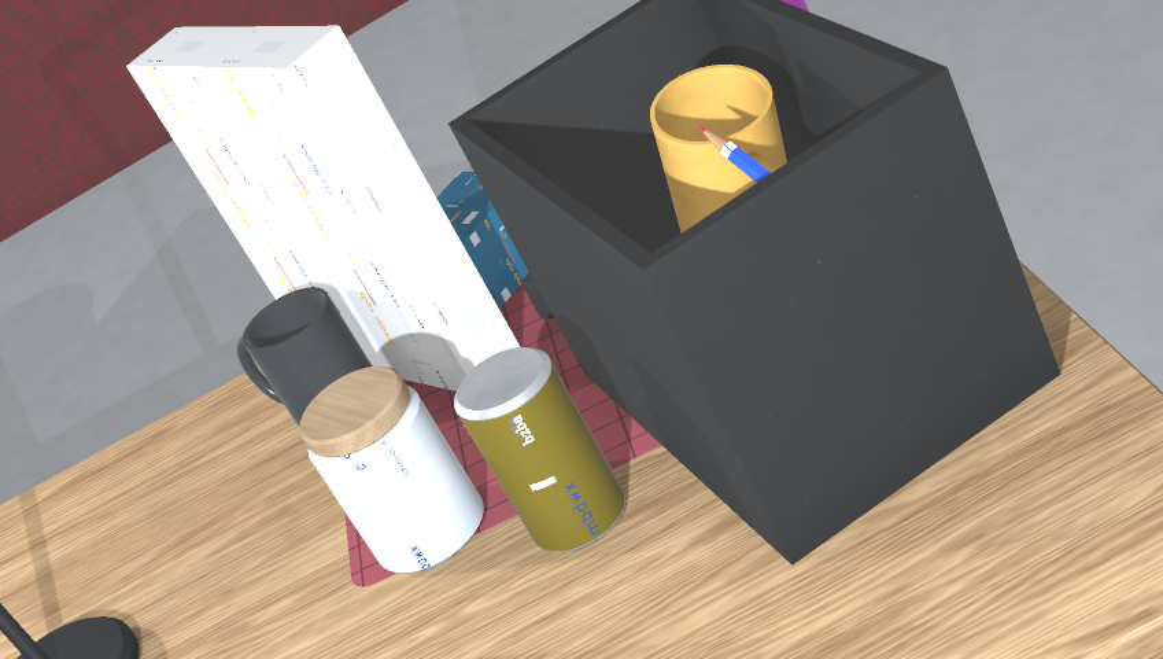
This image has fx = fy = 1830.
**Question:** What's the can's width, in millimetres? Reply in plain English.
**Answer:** For the can, the width is 64 millimeters.

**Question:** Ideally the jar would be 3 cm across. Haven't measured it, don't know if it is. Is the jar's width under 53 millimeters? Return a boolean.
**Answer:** False

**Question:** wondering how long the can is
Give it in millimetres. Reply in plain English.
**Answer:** The span of the can along its longest direction is 134 millimeters.

